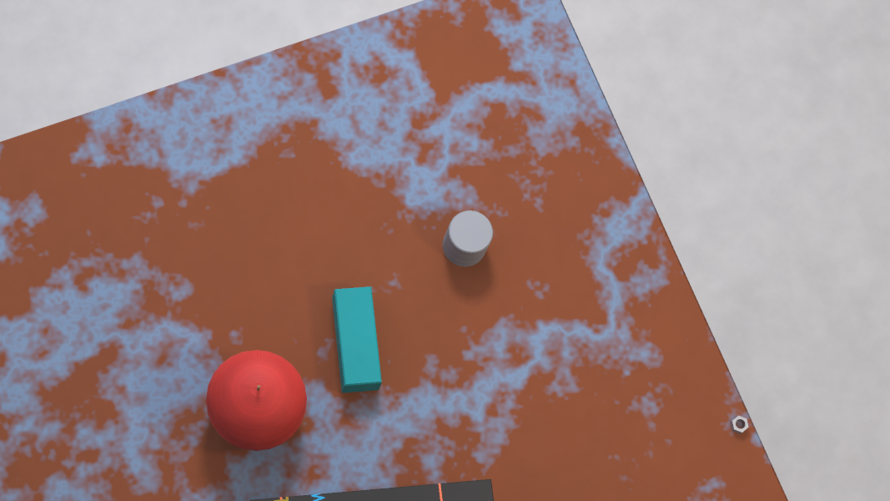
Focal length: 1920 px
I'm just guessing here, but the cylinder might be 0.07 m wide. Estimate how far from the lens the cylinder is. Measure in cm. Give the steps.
Physical size ≈ 3.6 cm
Edges: (448, 228), (487, 248)
Size in the image = √((487 − 448)² + (248 − 228)²) = 44 px
Distance = focal length × physical size ÷ size in the image = 1920 × 3.6 ÷ 44 = 157.1 cm
